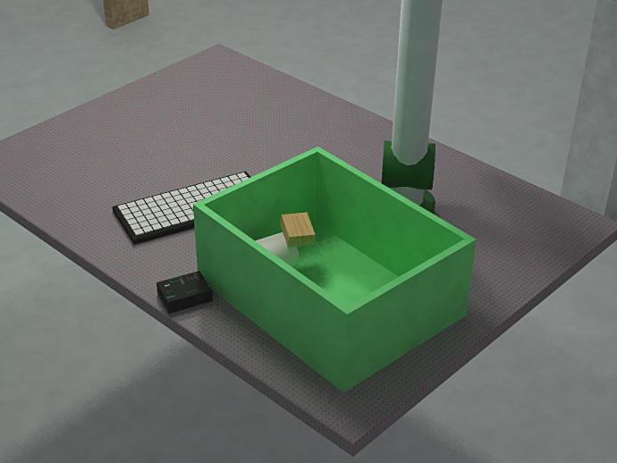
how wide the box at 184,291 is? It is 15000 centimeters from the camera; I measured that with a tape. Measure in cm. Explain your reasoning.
15000 centimeters can't be right, so I'll go by the picture.
Distance from the camera ~ 190.8 cm
Opposite edges: (161, 298), (208, 285)
Size in the image = sqrt((208 - 161)**2 + (298 - 285)**2) = 49 px
Focal length ~ 1050 px
Physical size = distance from the camera * size in the image / focal length = 190.8 * 49 / 1050 = 8.9 cm
